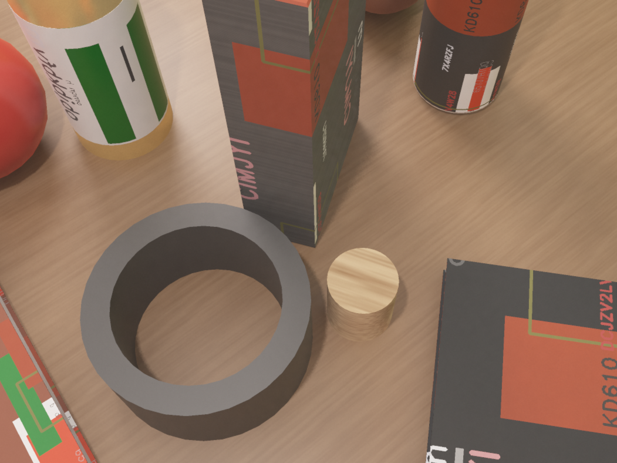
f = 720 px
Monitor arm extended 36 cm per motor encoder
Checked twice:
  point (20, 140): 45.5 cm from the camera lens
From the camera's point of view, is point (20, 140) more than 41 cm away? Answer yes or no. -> yes
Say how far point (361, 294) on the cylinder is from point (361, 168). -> I get 12.2 cm.
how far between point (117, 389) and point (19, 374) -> Straight line: 7.1 cm.
